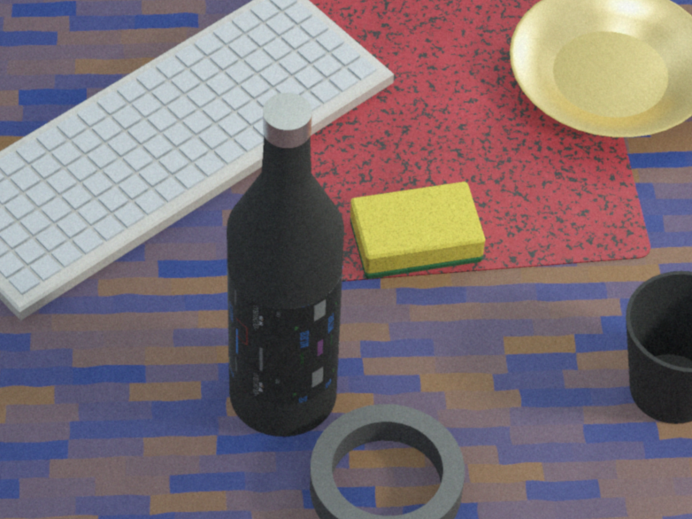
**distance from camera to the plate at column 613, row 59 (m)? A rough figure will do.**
~1.9 m.

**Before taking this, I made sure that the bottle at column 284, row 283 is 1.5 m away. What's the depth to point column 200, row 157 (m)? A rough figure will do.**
~1.8 m.

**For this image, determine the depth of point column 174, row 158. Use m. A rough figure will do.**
~1.8 m.

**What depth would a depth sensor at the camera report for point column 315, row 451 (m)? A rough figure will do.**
~1.6 m.

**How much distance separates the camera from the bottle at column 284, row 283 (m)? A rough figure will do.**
1.5 m.

